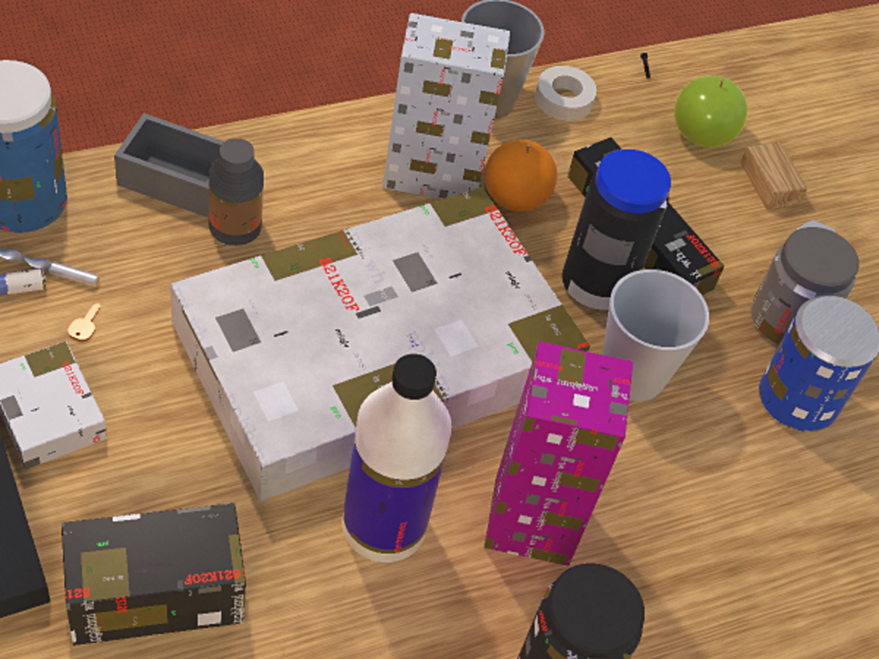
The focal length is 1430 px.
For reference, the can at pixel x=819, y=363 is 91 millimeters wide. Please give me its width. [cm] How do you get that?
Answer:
Physical size = 9.1 cm (as stated)
Answer: 9.1 cm
